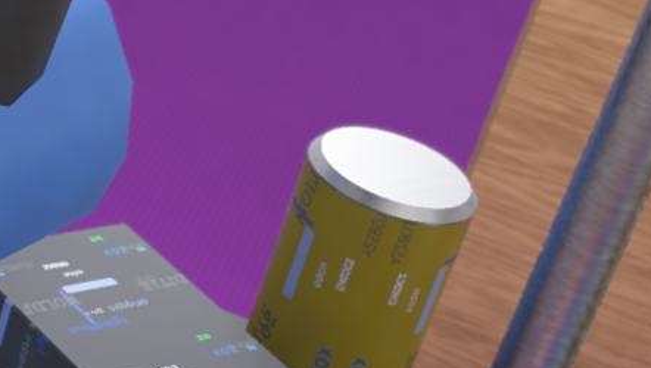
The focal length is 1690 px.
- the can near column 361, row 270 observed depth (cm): 61.1
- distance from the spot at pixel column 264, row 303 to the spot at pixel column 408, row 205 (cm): 7.6
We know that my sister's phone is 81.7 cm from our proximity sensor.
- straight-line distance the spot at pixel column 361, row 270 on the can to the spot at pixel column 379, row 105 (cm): 285
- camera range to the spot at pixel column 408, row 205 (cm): 60.4
